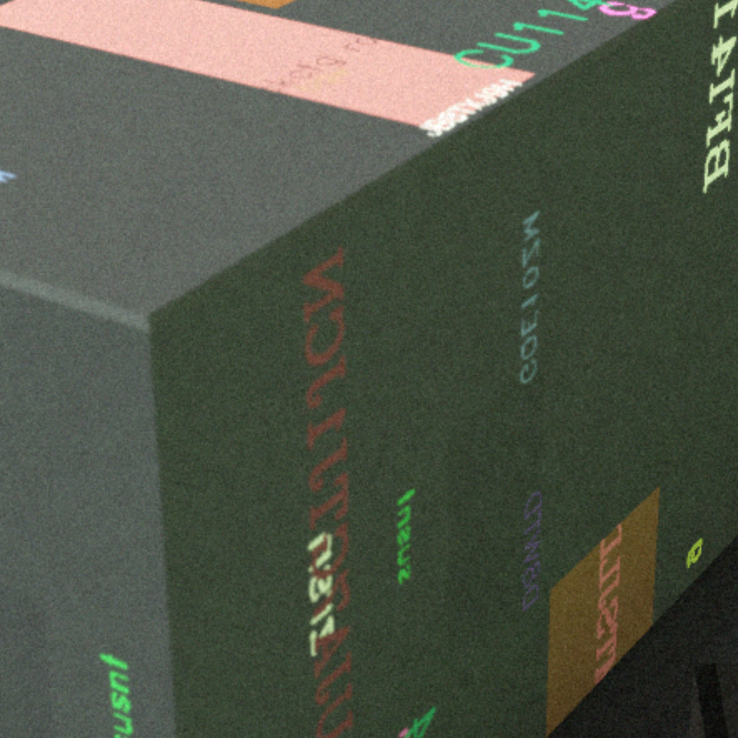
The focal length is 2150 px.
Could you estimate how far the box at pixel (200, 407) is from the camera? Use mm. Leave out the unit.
167
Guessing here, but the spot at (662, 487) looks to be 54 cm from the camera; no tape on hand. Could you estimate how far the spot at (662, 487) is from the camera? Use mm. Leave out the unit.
251
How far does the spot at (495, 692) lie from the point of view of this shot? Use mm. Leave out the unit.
226
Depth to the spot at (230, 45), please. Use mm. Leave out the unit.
211
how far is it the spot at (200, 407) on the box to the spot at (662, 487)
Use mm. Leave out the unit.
97
